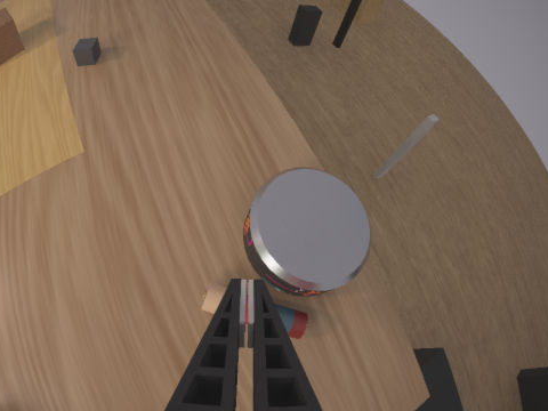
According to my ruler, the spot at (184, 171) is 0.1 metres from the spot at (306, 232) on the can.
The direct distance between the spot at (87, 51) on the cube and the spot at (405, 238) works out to 1.46 metres.
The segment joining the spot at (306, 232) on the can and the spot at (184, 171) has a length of 0.1 metres.
